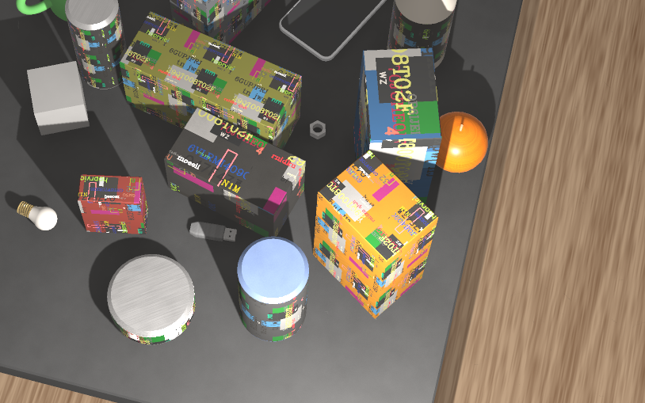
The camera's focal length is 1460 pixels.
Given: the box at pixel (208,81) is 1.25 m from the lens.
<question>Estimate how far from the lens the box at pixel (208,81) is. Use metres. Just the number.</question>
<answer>1.25</answer>
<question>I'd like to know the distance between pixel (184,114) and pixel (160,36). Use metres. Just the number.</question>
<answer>0.07</answer>
